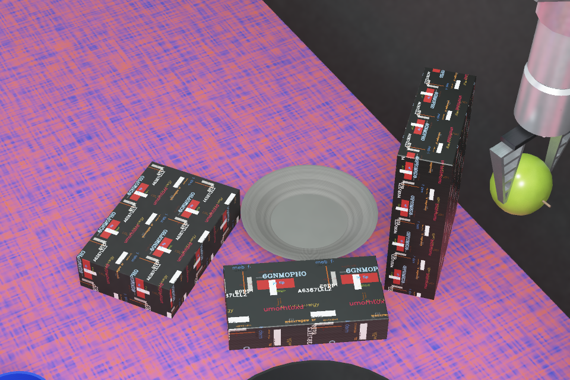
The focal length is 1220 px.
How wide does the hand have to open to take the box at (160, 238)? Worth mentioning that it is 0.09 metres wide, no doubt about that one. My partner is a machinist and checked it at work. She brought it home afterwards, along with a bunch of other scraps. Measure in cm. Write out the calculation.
Real size ~ 9.0 cm (given)
No estimate is needed, so the answer is 9.0 cm.
